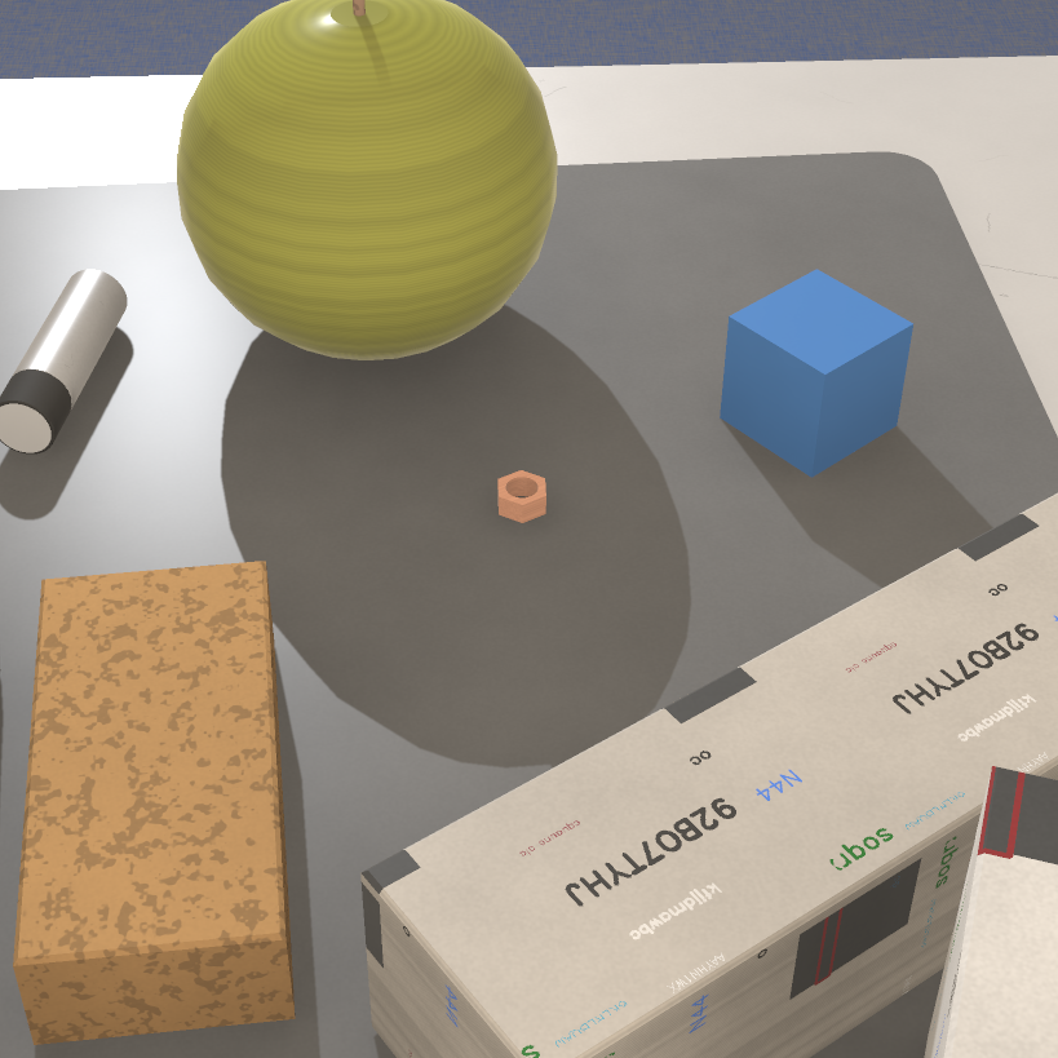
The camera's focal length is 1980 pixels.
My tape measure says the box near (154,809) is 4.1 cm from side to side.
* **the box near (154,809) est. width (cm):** 4.1
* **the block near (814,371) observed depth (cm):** 39.5
